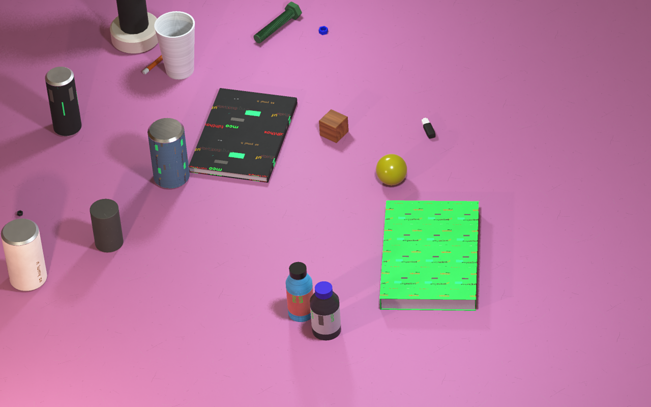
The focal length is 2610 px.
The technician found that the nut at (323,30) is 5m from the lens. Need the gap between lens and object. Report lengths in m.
5m.
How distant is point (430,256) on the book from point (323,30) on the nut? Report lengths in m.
0.67m.
